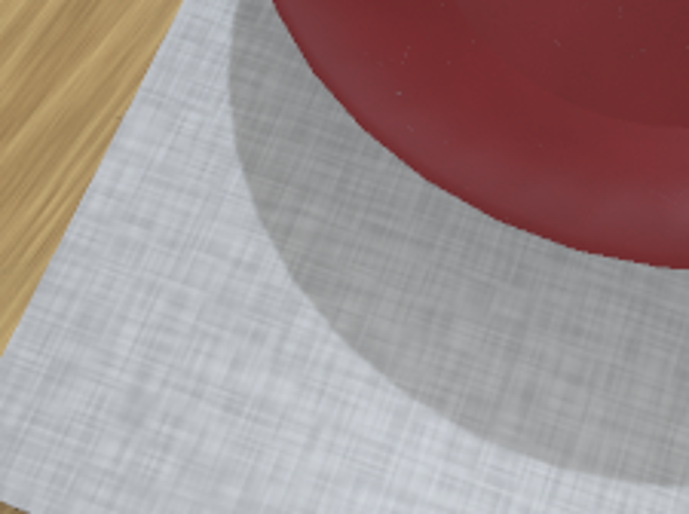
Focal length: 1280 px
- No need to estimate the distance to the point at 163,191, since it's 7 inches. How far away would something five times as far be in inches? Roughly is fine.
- 35 inches
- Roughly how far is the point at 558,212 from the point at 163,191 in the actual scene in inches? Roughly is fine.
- 2 inches
